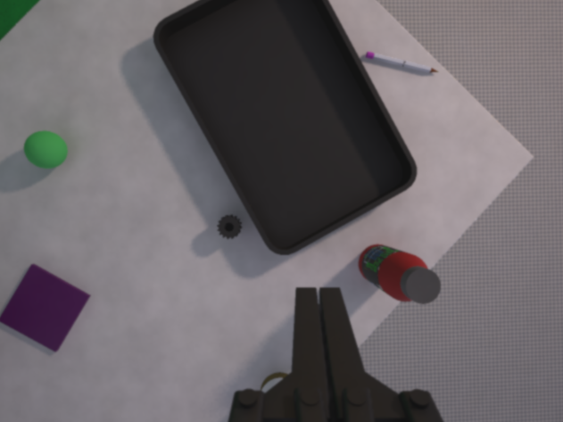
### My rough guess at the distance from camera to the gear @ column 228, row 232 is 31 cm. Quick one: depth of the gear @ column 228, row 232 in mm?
413 millimeters

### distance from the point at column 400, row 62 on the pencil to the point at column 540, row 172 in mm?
1039 millimeters

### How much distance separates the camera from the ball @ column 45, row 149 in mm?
388 millimeters

